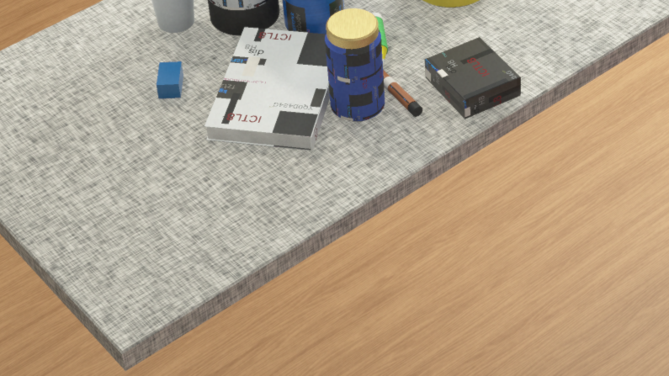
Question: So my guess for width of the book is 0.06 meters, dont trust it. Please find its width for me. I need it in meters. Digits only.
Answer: 0.13

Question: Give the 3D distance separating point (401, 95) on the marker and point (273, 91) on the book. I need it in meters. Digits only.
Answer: 0.15

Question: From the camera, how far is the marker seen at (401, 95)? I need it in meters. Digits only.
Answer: 1.87

